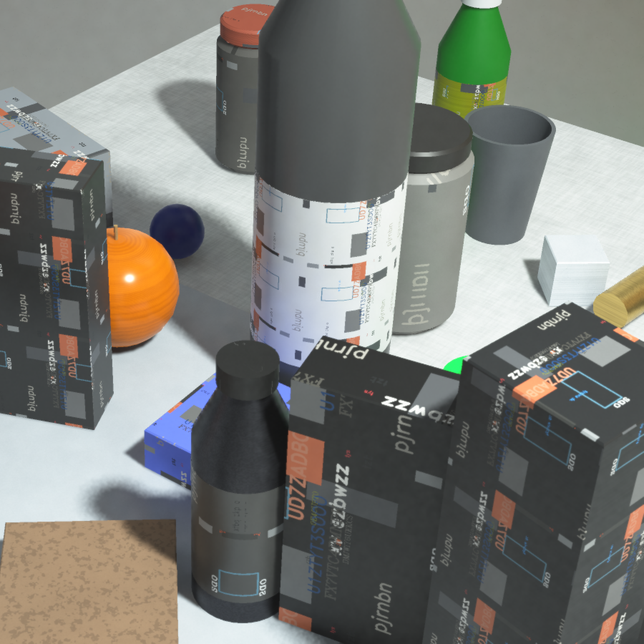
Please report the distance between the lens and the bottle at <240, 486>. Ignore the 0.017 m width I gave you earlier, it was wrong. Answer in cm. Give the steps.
Physical size ≈ 4.7 cm
Endpoints: (191, 478), (285, 483)
Size in the image = √((285 − 191)² + (483 − 478)²) = 94 px
Focal length ≈ 1360 px
Distance from the camera = focal length × physical size ÷ size in the image = 1360 × 4.7 ÷ 94 = 68.0 cm
